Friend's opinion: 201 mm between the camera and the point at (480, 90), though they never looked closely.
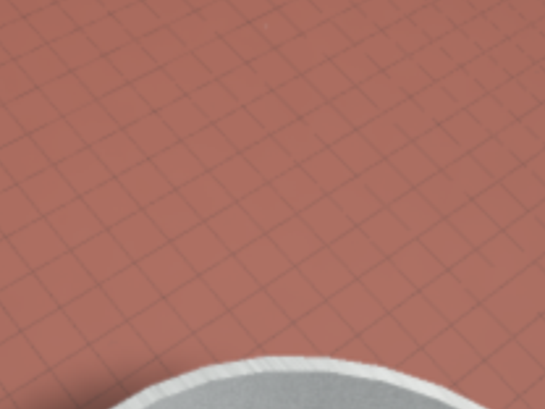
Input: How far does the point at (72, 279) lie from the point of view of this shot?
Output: 265 mm
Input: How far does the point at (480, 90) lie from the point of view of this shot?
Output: 343 mm
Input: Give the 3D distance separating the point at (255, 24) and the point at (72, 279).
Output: 109 mm
